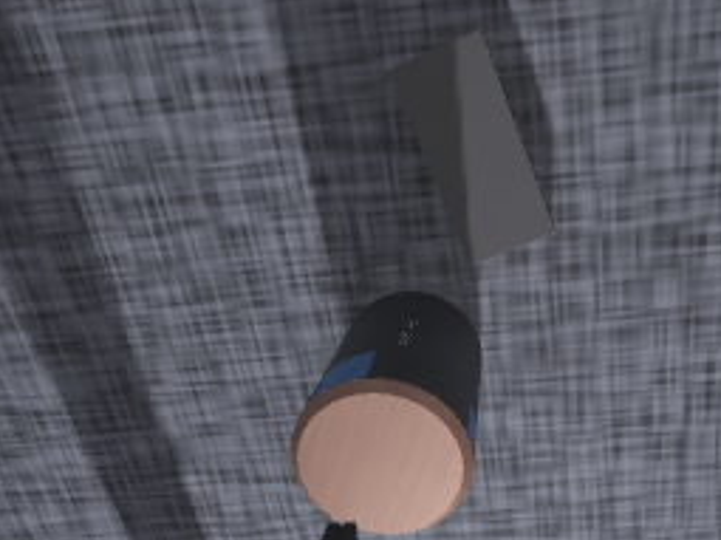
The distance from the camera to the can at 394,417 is 248 mm.
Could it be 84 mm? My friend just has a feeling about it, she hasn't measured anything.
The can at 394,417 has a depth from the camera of 248 mm.
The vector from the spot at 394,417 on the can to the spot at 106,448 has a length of 240 mm.
